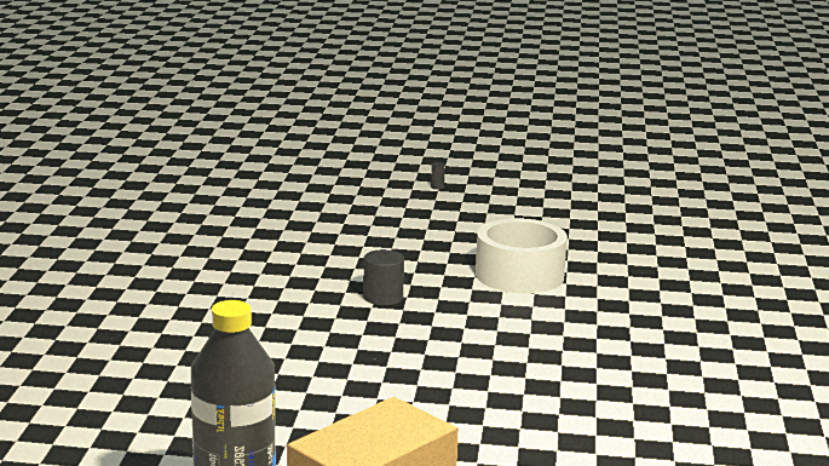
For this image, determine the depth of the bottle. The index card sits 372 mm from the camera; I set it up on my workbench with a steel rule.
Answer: 1157 mm.
